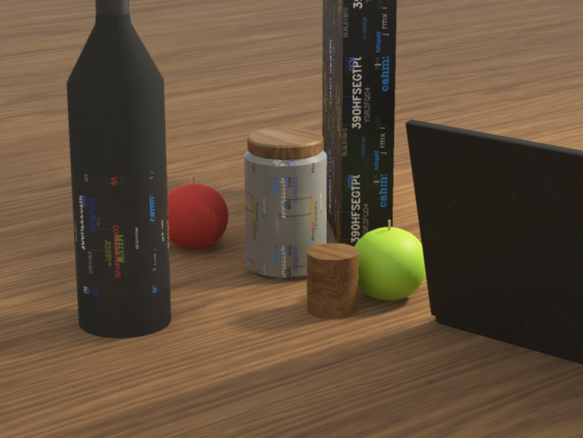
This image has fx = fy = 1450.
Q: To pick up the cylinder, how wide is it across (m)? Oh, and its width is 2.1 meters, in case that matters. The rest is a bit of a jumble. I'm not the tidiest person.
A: 2.1 meters can't be right. It looks like about 0.05 meters.
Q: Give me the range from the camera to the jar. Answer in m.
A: Approximately 1.46 meters.
